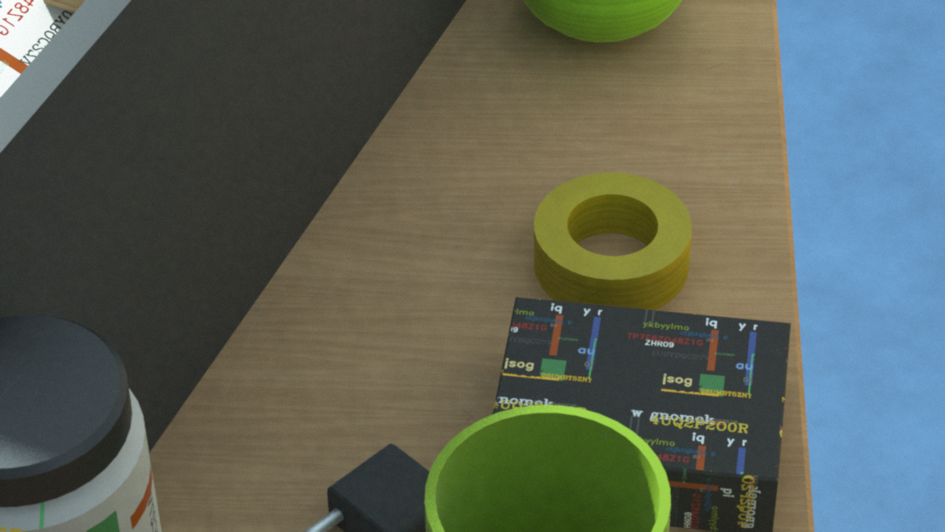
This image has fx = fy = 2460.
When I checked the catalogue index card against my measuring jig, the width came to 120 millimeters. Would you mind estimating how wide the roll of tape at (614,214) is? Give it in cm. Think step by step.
Distance from the camera ≈ 85.9 cm
Edge pixels: (534, 231), (690, 246)
Size in pixels = √((690 − 534)² + (246 − 231)²) = 157 px
Real size = distance from the camera × size in pixels ÷ focal length = 85.9 × 157 ÷ 2460 = 5.5 cm
